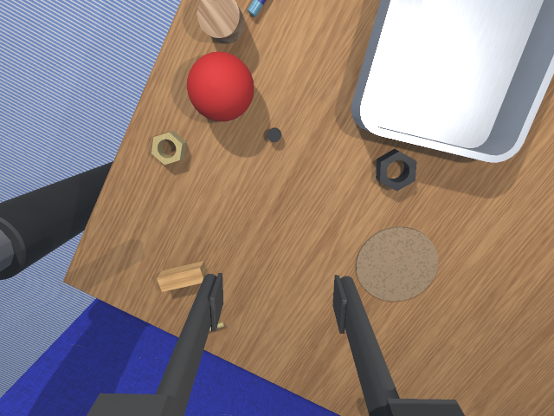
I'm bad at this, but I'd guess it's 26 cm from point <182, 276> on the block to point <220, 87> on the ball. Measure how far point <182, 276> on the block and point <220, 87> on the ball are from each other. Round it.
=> Around 23 cm, point to point.
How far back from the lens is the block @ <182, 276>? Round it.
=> 44 cm, roughly.
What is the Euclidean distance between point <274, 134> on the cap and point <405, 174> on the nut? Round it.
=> They're about 15 cm apart.
